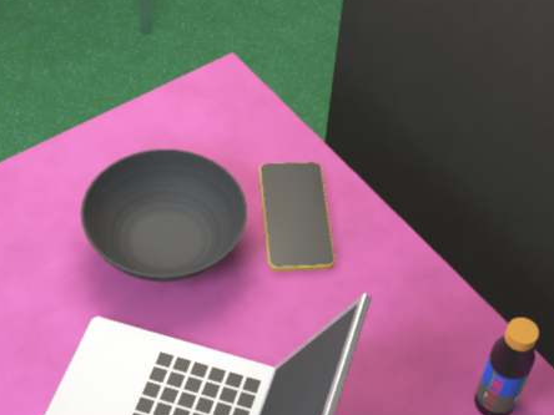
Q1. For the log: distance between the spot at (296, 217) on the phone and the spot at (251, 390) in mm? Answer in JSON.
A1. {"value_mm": 239}

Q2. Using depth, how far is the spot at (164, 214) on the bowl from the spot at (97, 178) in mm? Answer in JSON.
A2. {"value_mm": 90}

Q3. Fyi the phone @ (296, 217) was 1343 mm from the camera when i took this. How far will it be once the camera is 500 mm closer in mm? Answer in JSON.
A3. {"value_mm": 843}

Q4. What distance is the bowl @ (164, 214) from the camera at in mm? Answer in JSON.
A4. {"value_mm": 1340}

